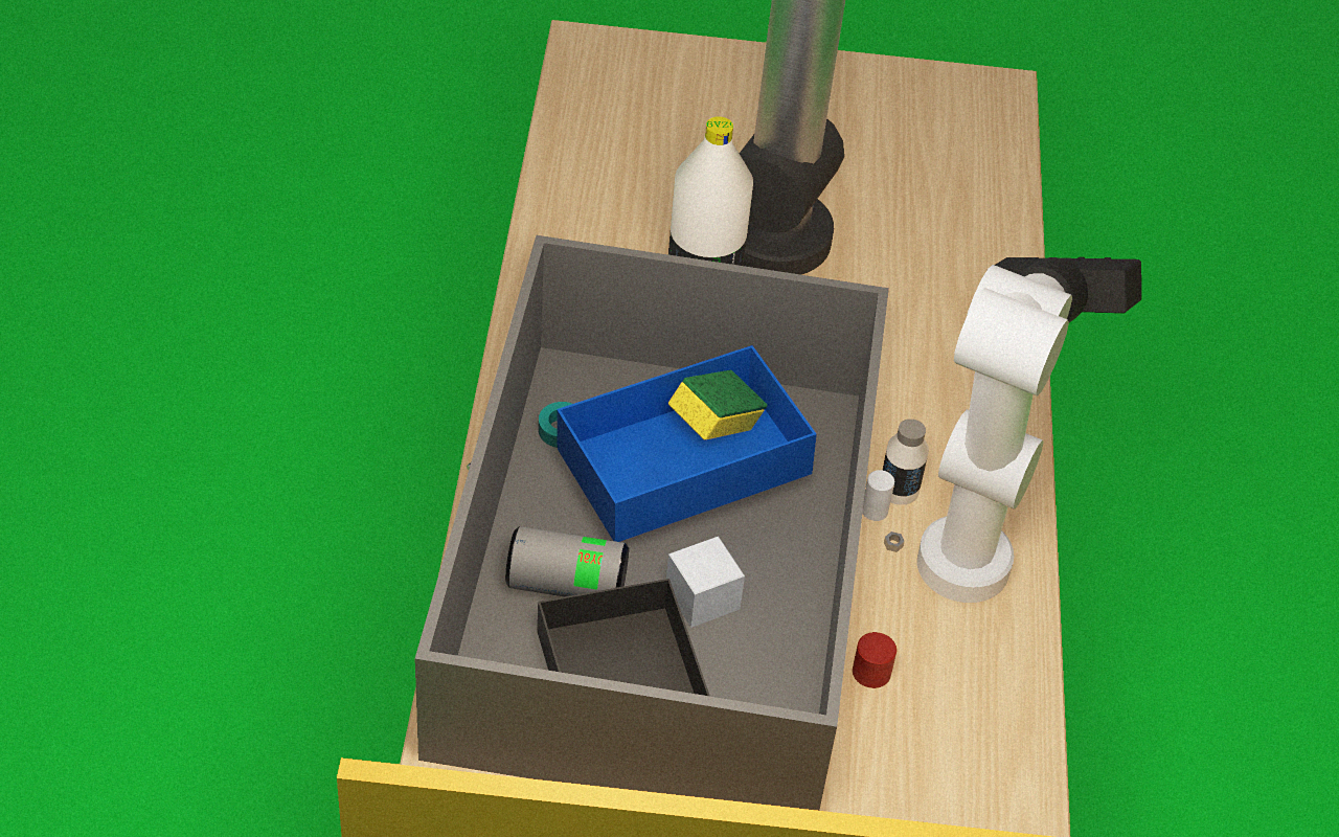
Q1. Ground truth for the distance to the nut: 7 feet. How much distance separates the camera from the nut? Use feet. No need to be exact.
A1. 7

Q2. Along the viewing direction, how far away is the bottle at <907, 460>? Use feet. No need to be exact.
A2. 7

